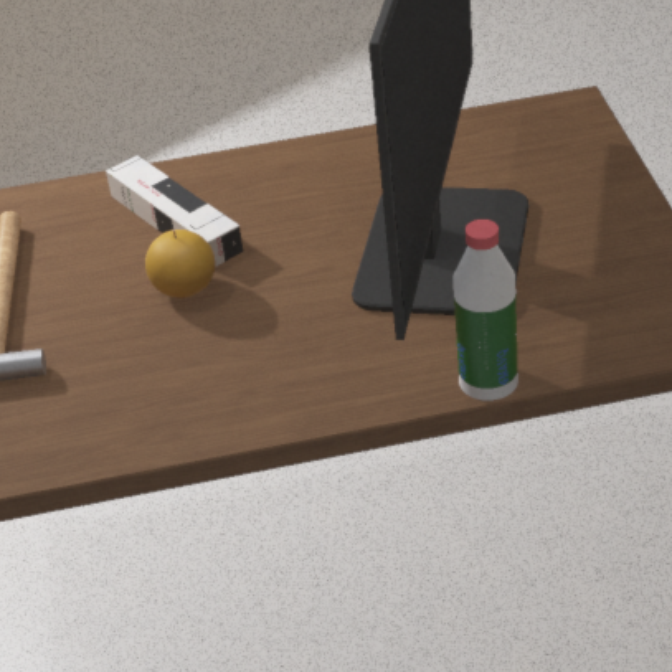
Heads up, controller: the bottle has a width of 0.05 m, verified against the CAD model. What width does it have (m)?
0.05 m
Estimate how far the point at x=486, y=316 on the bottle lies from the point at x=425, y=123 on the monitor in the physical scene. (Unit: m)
about 0.18 m
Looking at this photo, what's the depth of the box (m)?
about 1.54 m
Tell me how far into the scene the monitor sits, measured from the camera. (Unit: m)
about 1.33 m
